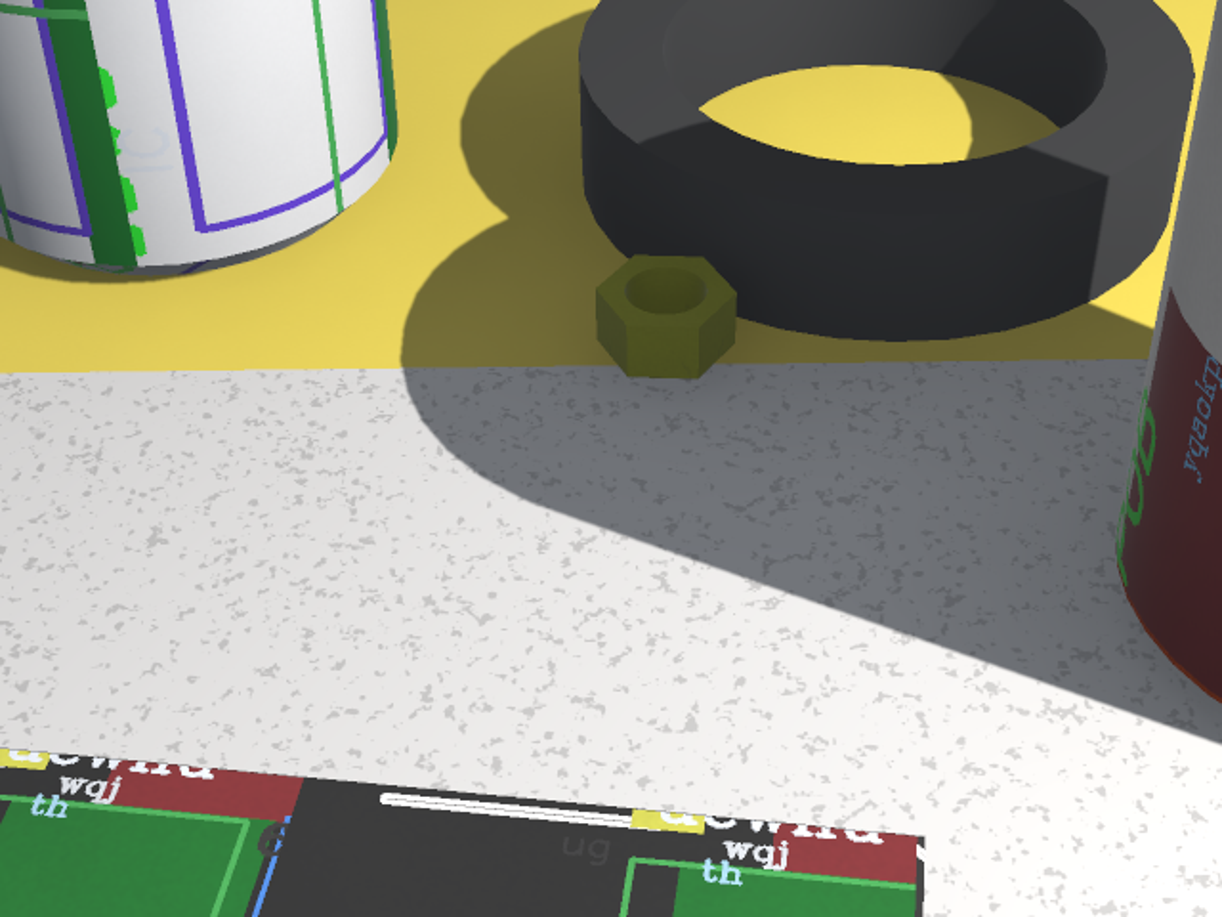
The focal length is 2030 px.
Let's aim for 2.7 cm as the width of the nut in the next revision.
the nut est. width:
2.2 cm
